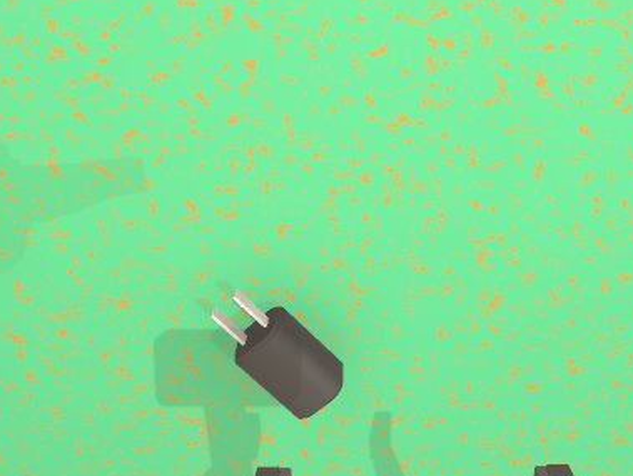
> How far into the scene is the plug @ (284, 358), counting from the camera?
About 13.8 in.
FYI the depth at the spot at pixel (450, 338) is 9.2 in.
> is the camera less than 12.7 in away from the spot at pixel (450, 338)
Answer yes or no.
Yes.
